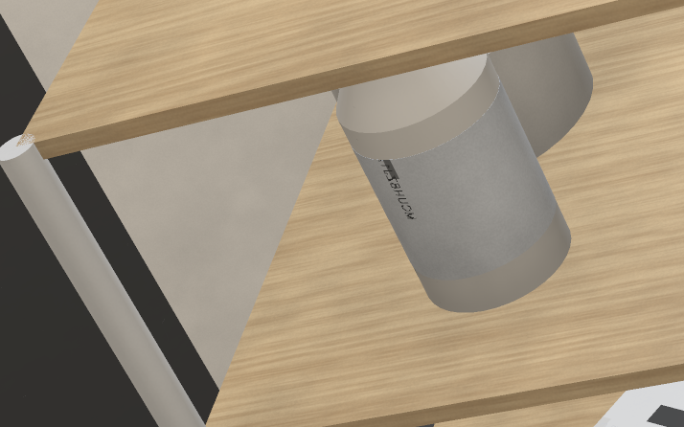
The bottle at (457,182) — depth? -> 799 millimetres.
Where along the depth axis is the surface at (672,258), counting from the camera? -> 807 millimetres.
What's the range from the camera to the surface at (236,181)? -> 1305 millimetres.
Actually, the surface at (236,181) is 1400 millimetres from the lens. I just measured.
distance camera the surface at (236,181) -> 1400 millimetres.
